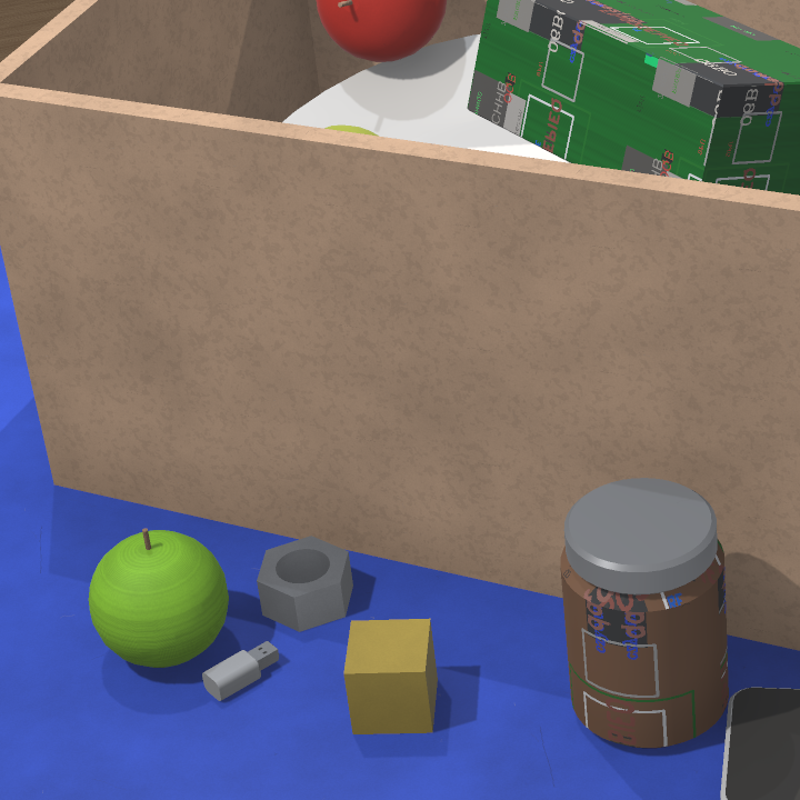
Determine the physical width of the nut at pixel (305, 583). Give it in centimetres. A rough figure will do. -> It's about 4 centimeters across.
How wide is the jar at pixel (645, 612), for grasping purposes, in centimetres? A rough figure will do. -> Approximately 6 centimeters.
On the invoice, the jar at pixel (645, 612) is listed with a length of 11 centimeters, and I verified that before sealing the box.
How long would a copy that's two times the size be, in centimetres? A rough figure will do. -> That would be 22 centimeters.
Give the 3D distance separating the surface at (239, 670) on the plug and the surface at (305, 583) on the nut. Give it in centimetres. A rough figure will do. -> 5 centimeters
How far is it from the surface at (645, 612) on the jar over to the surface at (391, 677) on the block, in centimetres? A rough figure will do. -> Straight line: 12 centimeters.
